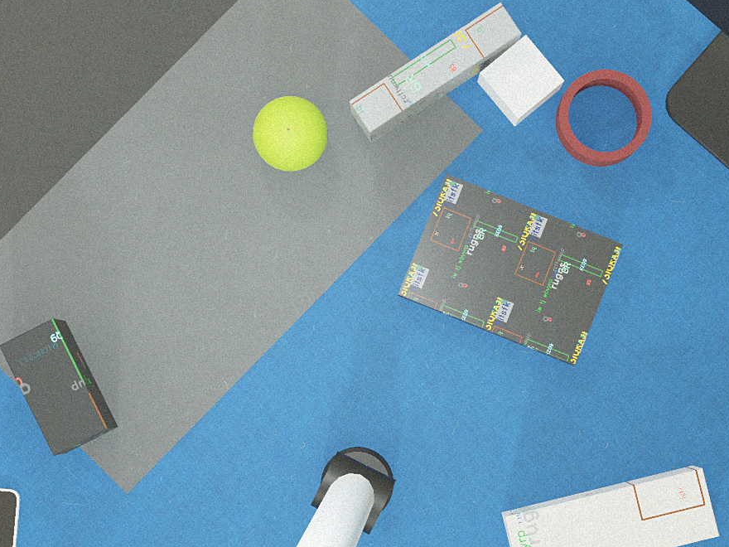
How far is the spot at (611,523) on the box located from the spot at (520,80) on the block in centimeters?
46 cm
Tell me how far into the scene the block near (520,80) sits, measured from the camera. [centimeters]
198 cm
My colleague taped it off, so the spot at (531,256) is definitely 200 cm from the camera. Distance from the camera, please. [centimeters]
200 cm
